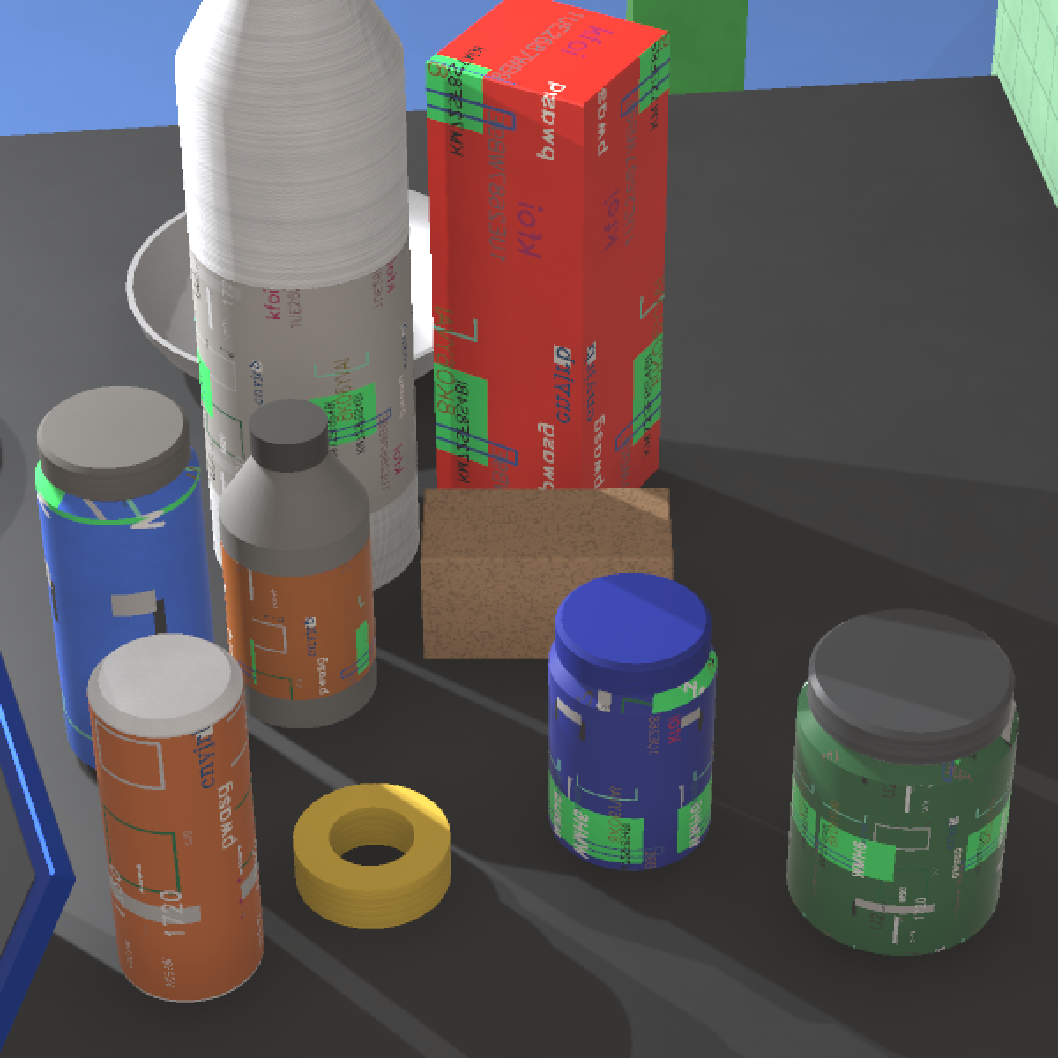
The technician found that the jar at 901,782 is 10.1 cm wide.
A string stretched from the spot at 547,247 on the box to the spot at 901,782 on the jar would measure 38.8 cm.
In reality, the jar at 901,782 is 10.1 cm wide.
